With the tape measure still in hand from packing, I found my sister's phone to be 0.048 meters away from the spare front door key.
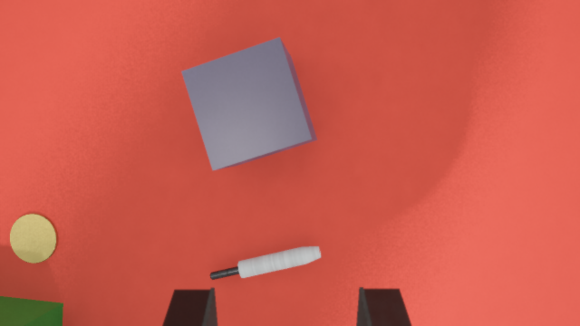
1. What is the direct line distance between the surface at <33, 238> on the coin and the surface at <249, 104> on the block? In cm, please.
13 cm.
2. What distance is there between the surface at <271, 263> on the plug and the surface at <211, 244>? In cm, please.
3 cm.
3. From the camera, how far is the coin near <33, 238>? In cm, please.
21.4 cm.
